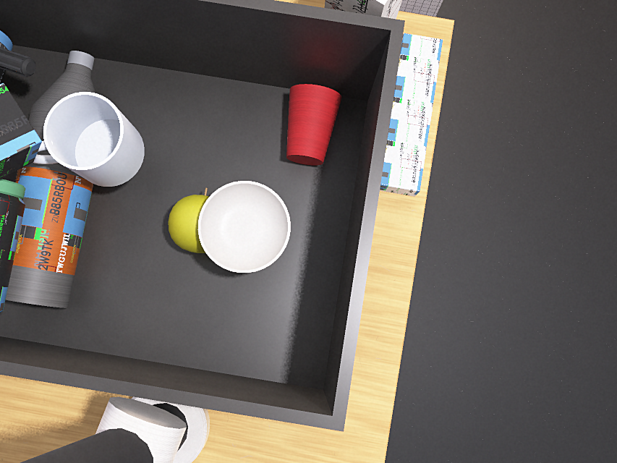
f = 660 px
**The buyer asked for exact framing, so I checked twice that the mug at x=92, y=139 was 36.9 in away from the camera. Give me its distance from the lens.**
That's 36.9 in.

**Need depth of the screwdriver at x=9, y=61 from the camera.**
34.8 in.

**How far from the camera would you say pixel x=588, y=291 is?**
It's 84.5 in away.

